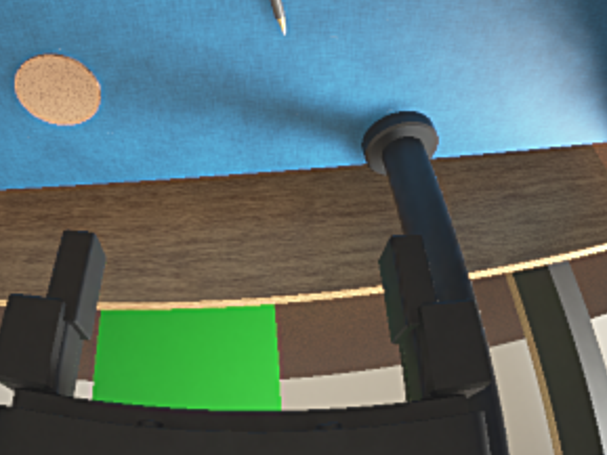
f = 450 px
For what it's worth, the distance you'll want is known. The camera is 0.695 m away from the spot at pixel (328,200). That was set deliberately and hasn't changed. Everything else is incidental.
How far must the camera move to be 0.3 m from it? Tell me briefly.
Going by the figure you gave, it's 0.395 m.

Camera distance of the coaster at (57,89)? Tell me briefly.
The camera is 0.429 m from the coaster at (57,89).

